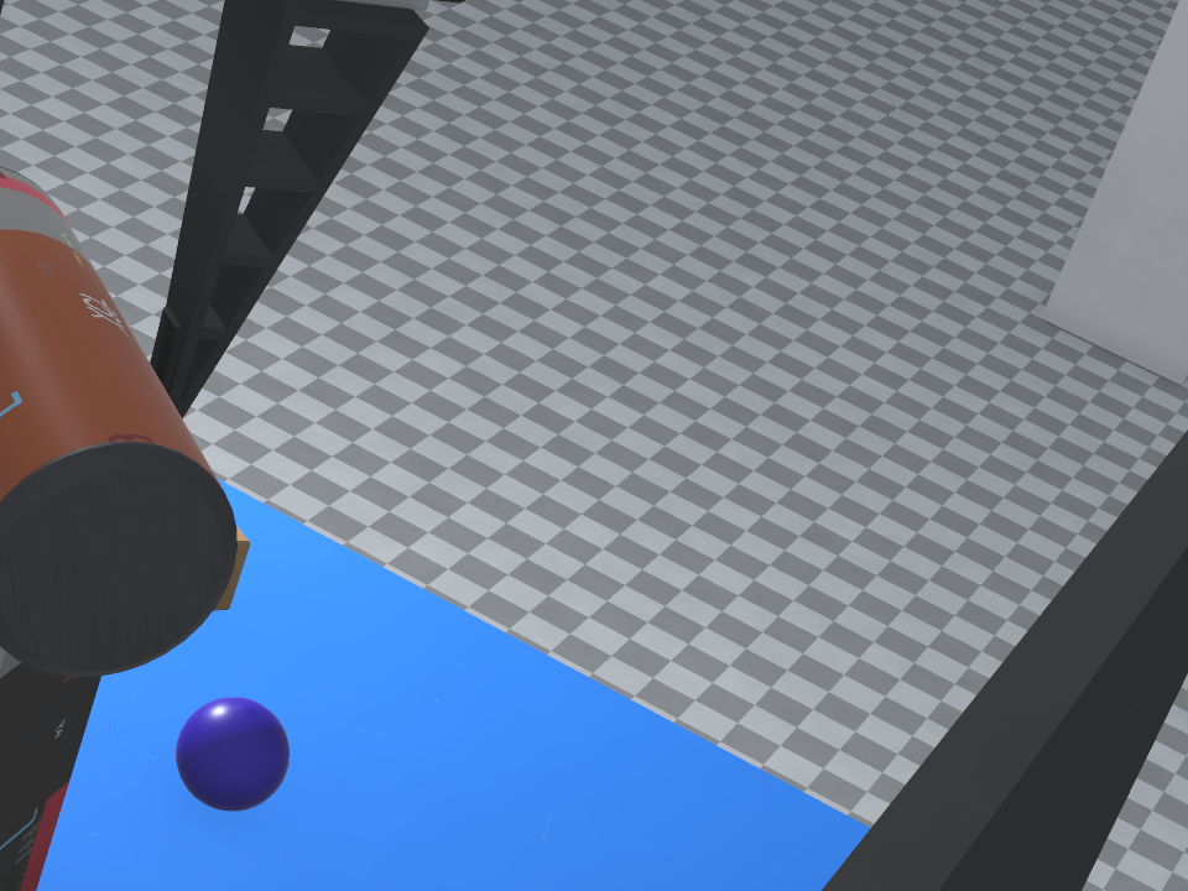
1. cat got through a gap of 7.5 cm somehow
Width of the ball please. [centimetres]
In reality, the ball is 3.9 cm wide.
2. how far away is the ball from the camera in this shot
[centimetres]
Seen from the camera, the ball lies at a depth of 113.6 cm.
